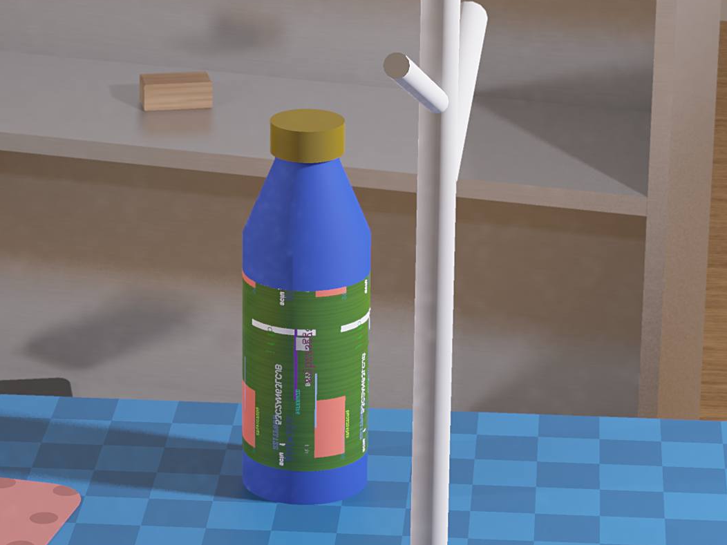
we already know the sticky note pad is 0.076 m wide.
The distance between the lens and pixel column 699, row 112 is 2.32 m.
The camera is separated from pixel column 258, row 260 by 1.33 m.
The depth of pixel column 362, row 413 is 1.36 m.
